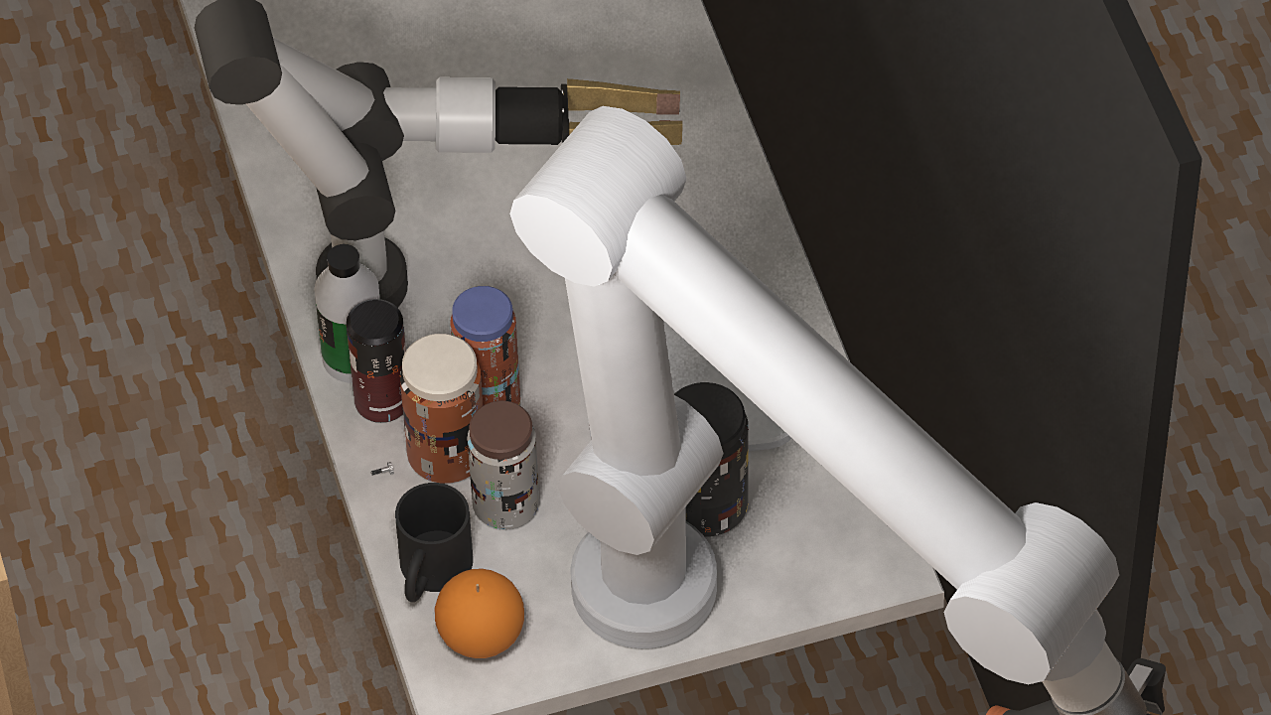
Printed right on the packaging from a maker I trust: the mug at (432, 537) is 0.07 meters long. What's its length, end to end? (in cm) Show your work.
Real span = 7.0 cm, as given
There's nothing to calculate: the length is 7.0 cm.
